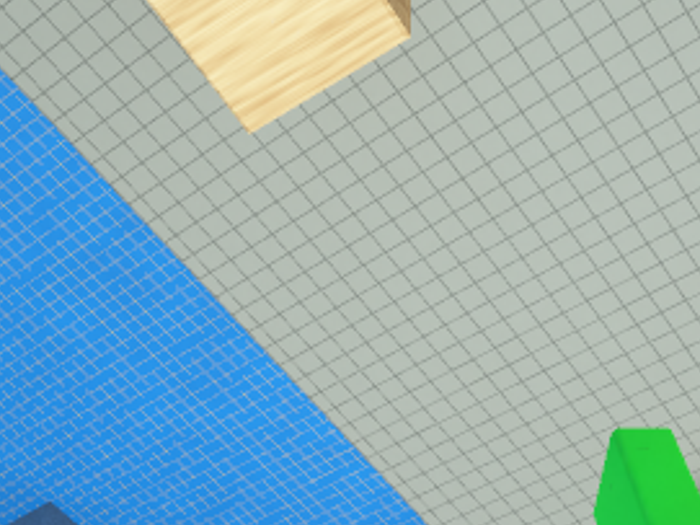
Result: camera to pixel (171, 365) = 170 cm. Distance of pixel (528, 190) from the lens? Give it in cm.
44.1 cm.
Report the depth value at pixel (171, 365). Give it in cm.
170 cm.
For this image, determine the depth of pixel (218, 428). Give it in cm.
176.8 cm.
